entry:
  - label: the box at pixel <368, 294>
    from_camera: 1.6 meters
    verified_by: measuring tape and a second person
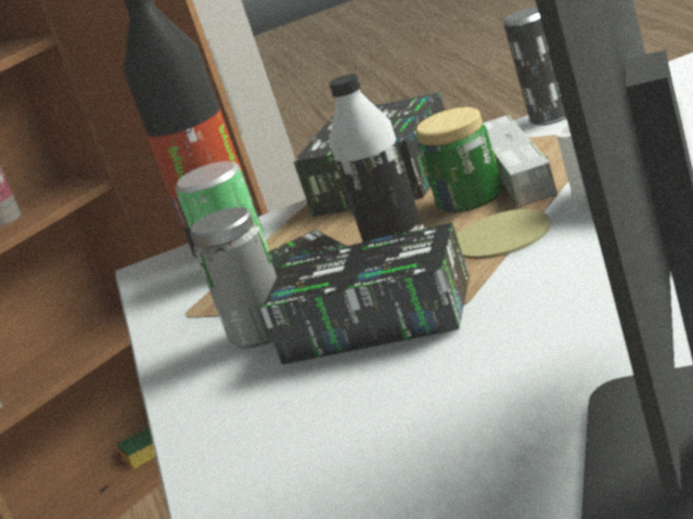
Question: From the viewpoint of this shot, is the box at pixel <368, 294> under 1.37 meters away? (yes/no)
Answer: no

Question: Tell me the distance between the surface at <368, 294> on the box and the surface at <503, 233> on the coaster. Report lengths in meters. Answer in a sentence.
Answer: A string stretched from the surface at <368, 294> on the box to the surface at <503, 233> on the coaster would measure 0.28 meters.

